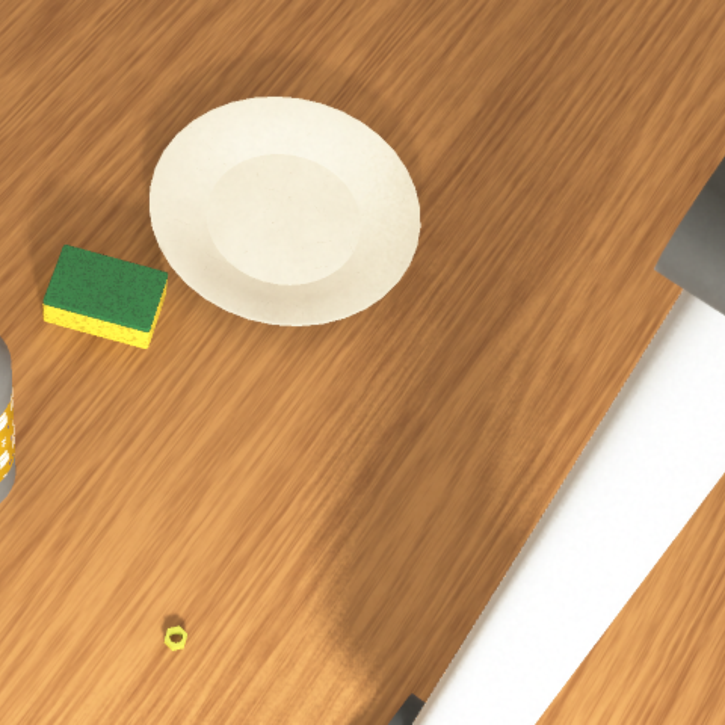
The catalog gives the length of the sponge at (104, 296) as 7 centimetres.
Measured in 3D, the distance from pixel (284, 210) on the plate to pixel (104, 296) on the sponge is 15 centimetres.
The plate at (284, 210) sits 119 centimetres from the camera.
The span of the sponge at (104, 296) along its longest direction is 7 centimetres.
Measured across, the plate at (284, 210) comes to 18 centimetres.
